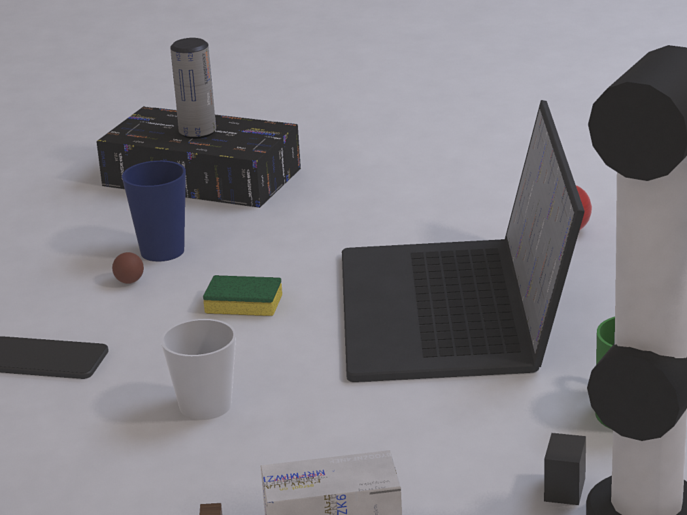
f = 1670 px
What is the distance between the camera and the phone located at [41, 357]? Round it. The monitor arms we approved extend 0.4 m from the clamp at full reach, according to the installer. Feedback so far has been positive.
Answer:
Roughly 2 m
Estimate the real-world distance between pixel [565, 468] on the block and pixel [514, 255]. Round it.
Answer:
Roughly 0.5 m
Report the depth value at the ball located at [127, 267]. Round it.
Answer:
Roughly 2.1 m
